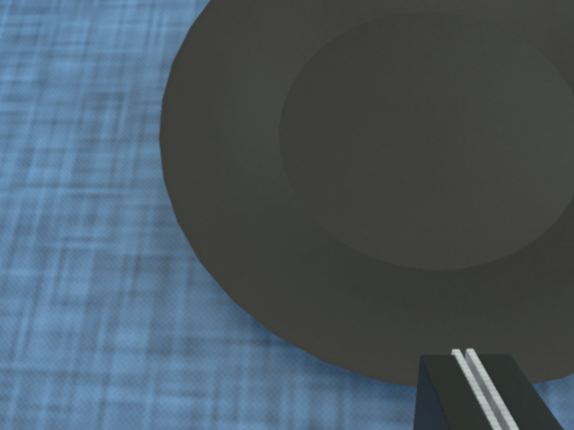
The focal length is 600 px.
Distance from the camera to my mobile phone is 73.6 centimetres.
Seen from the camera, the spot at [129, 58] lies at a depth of 26.8 centimetres.
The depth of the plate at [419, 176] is 22.9 centimetres.
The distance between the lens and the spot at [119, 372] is 21.2 centimetres.
